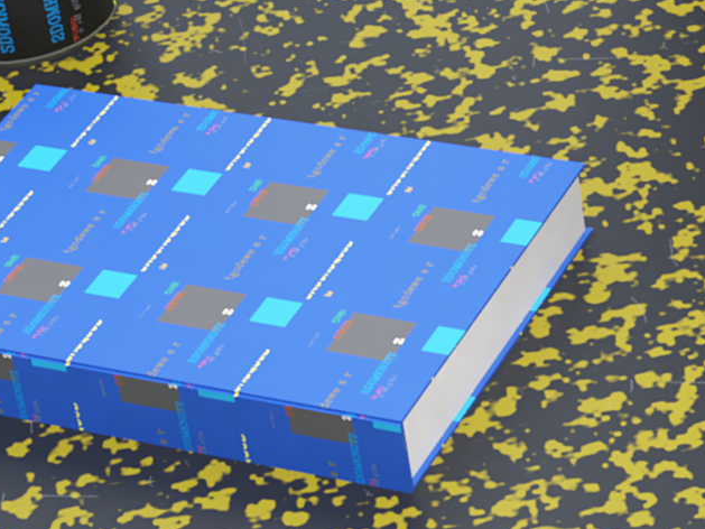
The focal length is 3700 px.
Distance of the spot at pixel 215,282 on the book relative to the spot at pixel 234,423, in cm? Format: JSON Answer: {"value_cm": 6}
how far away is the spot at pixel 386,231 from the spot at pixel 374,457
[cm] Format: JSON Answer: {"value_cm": 9}
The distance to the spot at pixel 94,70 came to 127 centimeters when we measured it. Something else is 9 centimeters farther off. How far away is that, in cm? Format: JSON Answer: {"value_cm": 136}
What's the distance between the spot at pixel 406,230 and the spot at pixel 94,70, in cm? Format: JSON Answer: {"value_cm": 19}
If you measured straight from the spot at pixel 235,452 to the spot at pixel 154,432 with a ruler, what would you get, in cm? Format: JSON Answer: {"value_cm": 3}
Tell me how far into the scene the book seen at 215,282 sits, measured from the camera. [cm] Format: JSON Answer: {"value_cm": 111}
